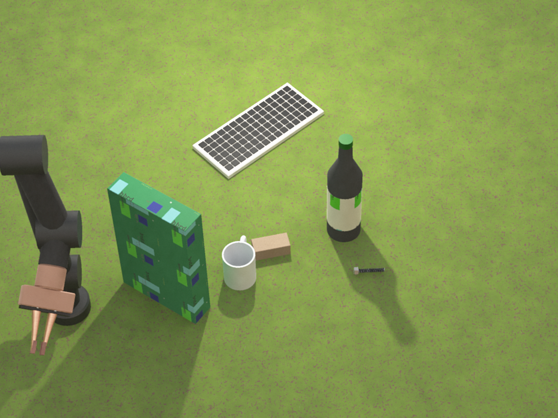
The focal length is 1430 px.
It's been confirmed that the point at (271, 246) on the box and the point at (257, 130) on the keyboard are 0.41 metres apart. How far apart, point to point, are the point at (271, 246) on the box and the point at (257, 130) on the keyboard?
0.41 metres

